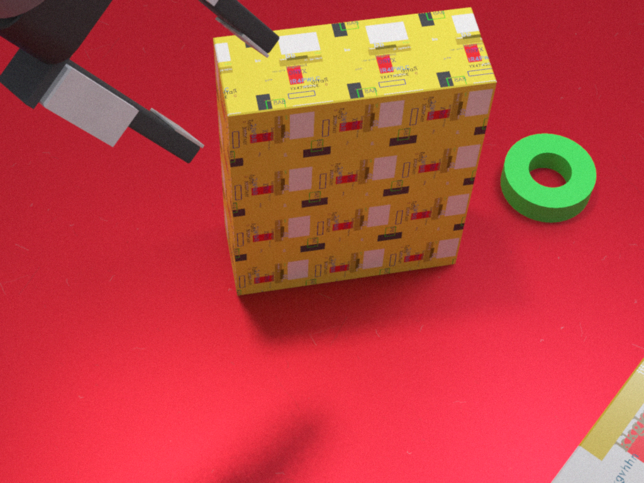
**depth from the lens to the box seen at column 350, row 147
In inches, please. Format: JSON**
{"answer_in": 29.4}

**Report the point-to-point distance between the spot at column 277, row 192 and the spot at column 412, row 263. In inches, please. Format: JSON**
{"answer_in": 5.8}

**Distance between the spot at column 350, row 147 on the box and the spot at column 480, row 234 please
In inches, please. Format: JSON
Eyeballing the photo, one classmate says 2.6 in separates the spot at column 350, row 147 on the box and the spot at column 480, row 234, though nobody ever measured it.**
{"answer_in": 7.5}

